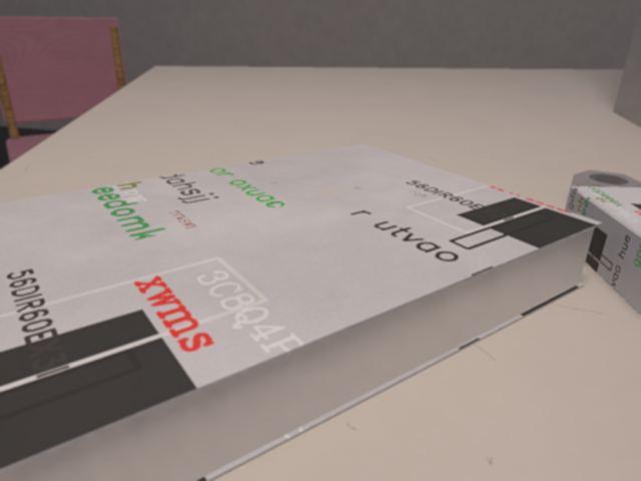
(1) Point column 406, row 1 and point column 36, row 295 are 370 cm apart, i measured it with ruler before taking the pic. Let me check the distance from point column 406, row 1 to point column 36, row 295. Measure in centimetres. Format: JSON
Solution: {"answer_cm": 370}
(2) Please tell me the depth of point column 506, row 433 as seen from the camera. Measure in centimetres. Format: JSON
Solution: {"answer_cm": 15.5}
